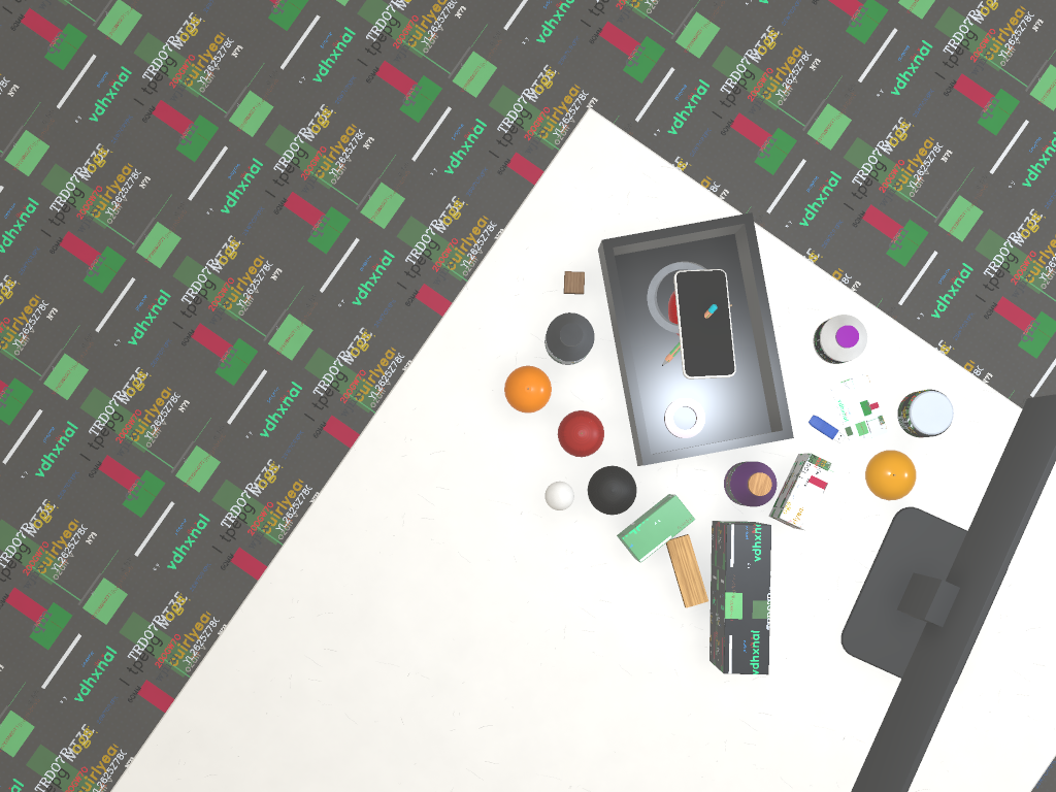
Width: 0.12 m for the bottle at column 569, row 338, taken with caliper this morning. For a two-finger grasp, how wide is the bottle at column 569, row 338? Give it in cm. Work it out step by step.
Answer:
Real span = 12.0 cm (given)
There's nothing to calculate: the width is 12.0 cm.
